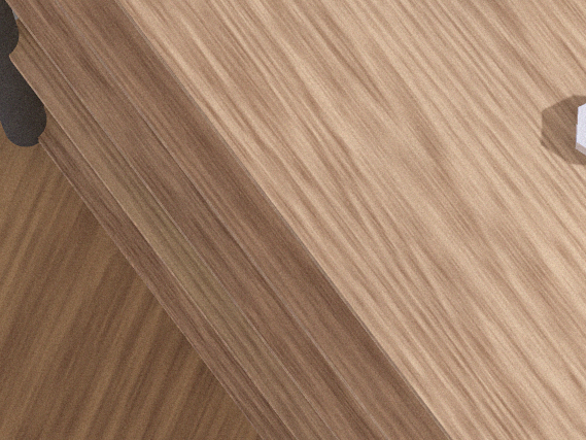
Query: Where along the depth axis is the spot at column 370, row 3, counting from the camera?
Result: 1.175 m
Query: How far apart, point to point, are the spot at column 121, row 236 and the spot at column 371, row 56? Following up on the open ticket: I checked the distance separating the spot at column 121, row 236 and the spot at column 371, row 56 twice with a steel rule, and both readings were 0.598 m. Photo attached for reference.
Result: 0.598 m
